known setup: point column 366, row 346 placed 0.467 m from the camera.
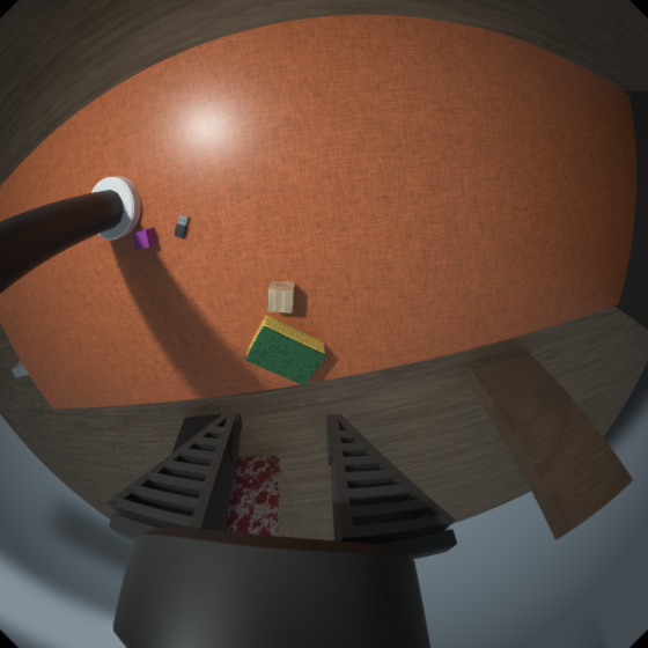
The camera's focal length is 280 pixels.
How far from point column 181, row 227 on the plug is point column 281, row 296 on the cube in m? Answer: 0.179 m
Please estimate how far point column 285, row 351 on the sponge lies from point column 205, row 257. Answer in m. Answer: 0.185 m
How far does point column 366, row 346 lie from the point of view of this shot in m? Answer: 0.467 m
